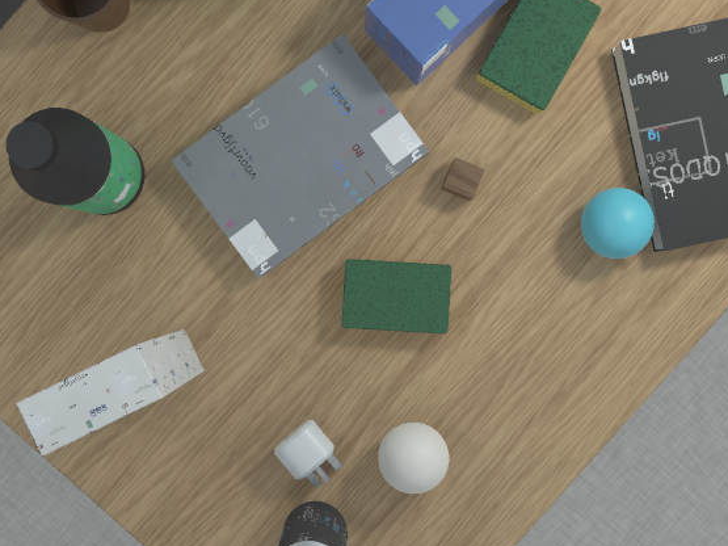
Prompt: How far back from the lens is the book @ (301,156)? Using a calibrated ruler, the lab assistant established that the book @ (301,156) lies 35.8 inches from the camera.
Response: 35.8 inches

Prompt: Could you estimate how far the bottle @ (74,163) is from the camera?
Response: 29.8 inches

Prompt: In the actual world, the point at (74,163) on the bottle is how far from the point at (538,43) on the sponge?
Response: 16.5 inches

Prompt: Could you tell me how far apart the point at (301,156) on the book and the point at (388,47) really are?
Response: 4.9 inches

